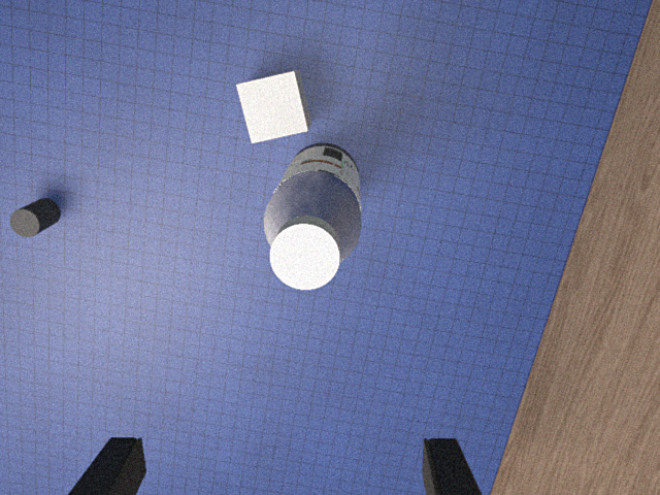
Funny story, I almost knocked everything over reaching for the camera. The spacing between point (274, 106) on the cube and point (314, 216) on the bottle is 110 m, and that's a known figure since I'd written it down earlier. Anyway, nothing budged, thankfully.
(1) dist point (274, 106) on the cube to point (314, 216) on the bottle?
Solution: 110 m can't be right. It looks like about 114 mm.
